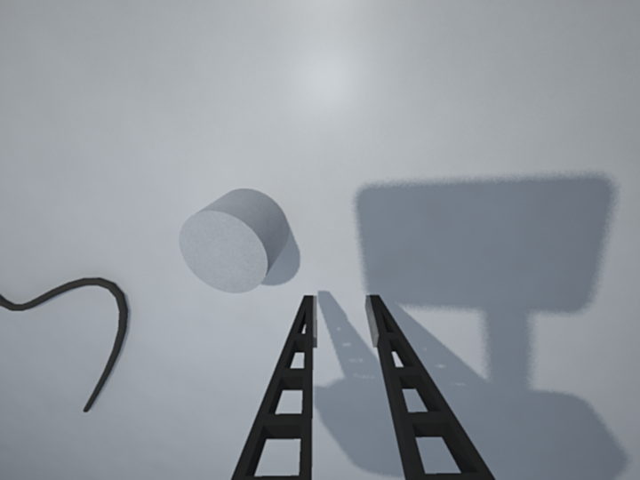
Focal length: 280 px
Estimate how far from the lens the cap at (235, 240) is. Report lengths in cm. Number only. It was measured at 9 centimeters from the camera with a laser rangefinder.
9
